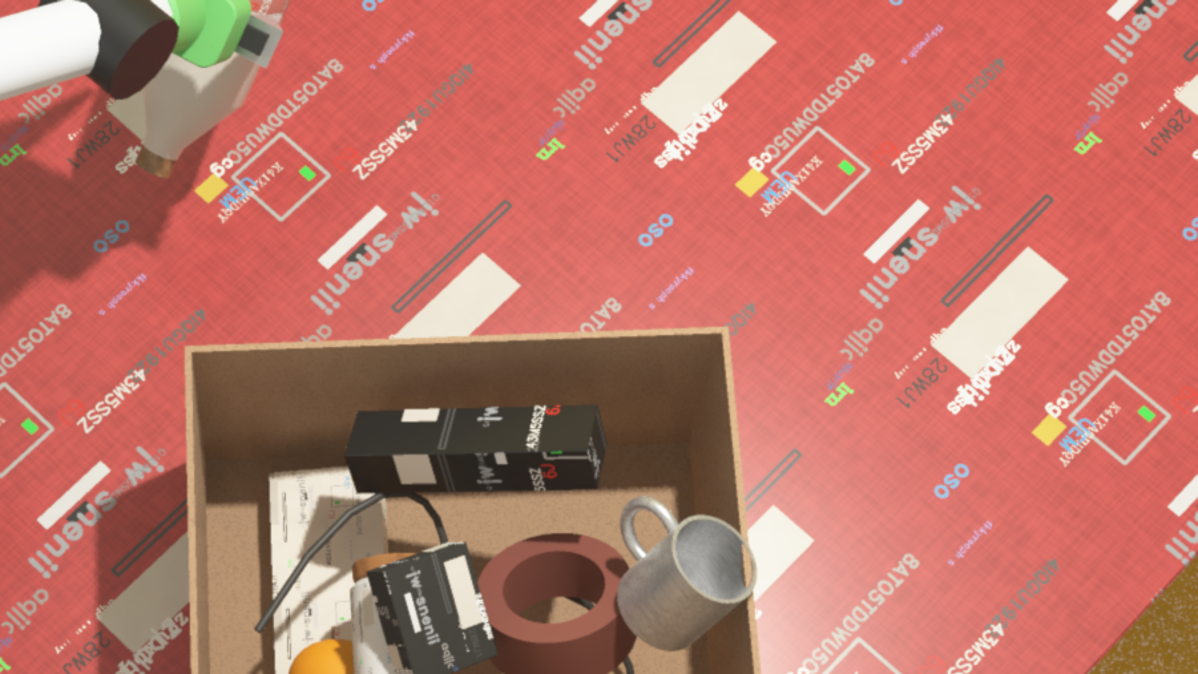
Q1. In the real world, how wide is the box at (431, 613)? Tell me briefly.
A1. Somewhere near 0.08 m.

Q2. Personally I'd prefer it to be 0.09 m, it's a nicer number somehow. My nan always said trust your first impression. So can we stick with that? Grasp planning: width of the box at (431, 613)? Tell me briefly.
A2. Just about 0.08 m.

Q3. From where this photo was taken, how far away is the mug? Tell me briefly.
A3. 2 m, roughly.

